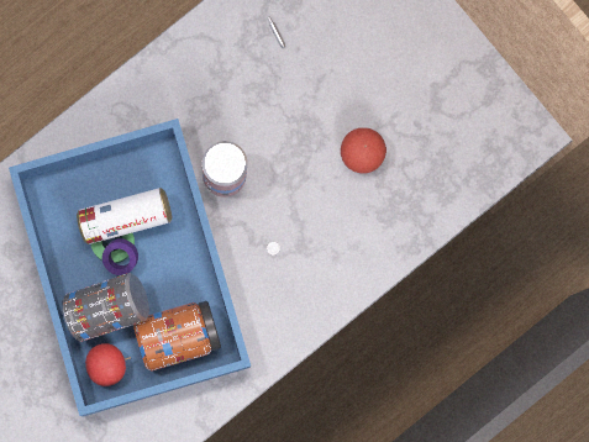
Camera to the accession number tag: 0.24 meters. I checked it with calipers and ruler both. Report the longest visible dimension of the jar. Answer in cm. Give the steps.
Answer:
Distance: about 254.6 cm
Endpoints: (140, 345), (213, 324)
Span in the image = sqrt((213 - 140)^2 + (345 - 324)^2) = 76 px
Focal length: about 1750 px
Real span = distance * span in the image / focal length = 254.6 * 76 / 1750 = 11.1 cm
